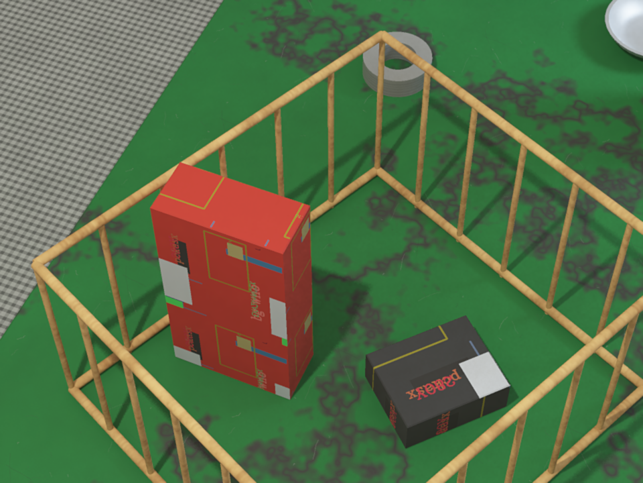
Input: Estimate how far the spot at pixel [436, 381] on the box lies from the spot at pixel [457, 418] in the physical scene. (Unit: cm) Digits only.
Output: 3
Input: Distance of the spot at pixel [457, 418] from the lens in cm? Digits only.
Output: 92.6
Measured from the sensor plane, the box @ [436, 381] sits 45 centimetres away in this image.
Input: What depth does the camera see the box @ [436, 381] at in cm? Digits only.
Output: 45
